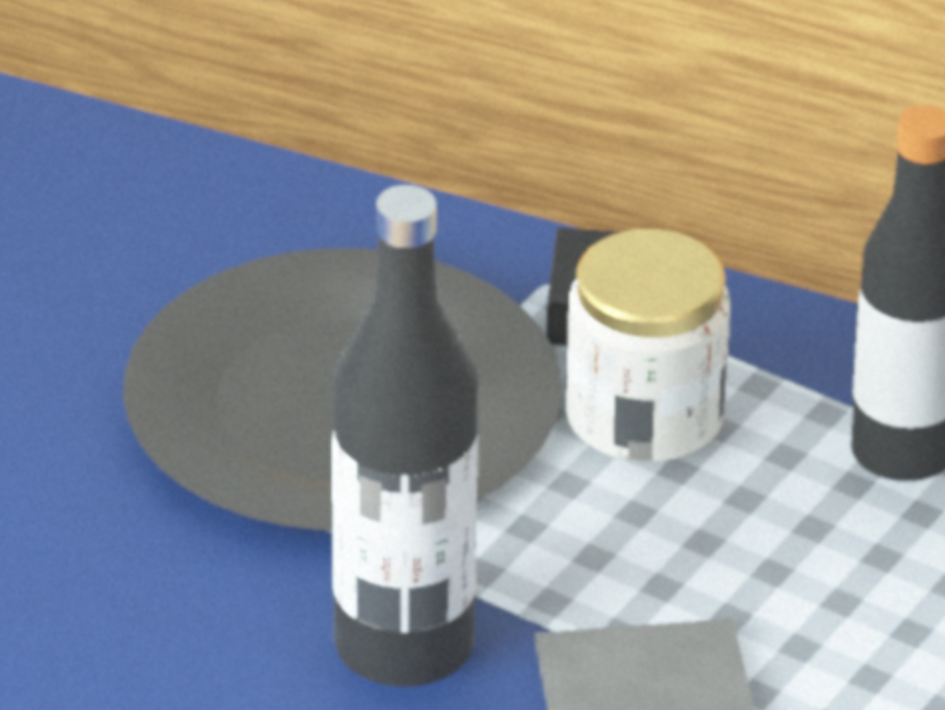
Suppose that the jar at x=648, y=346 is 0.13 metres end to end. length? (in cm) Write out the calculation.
True size = 13.0 cm (your figure)
There's nothing to calculate: the length is 13.0 cm.
